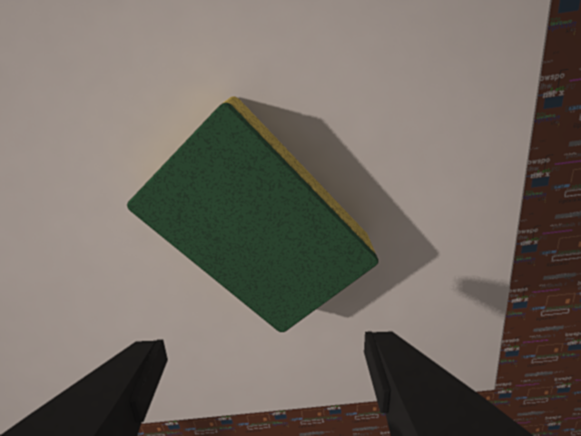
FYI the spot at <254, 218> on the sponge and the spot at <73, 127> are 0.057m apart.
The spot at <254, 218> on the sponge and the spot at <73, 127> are 0.057m apart.
